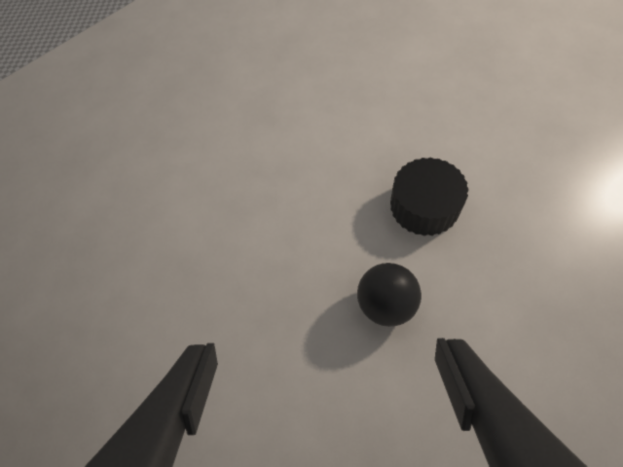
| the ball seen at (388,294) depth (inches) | 9.8 |
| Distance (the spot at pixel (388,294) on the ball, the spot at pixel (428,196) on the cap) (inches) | 3.5 |
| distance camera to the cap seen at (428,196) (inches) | 11.7 |
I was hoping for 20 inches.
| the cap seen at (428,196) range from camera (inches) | 11.7 |
